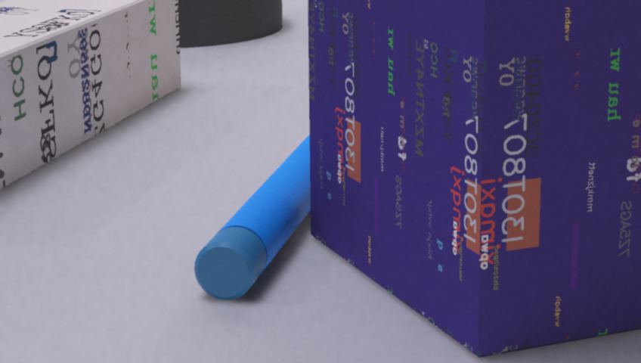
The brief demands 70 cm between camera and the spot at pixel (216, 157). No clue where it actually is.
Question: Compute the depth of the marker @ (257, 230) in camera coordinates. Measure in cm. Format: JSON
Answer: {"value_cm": 35.5}

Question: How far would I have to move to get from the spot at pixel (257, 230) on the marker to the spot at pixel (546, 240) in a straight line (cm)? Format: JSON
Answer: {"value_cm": 7.6}

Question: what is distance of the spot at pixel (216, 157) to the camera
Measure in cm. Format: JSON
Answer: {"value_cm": 47}

